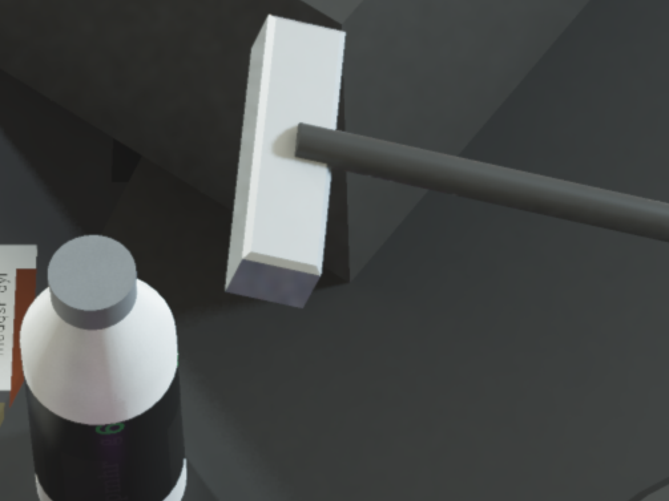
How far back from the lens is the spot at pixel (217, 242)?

approx. 7.9 ft

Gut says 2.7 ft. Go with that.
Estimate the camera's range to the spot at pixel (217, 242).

approx. 7.9 ft

